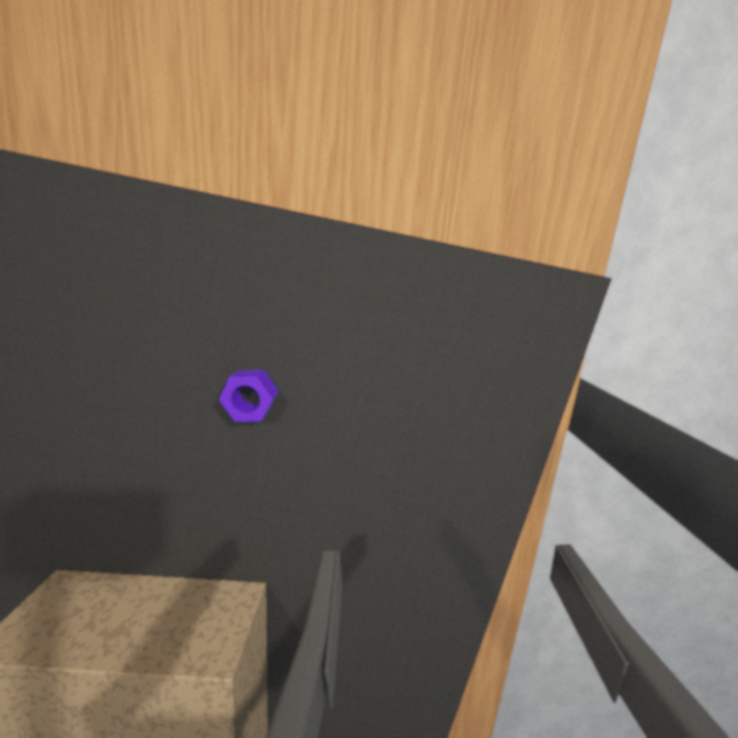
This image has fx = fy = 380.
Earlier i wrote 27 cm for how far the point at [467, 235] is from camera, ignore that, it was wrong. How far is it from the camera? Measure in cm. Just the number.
19.7

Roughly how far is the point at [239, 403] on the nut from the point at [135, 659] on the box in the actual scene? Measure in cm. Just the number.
14.6

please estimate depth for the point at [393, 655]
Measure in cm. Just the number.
27.1

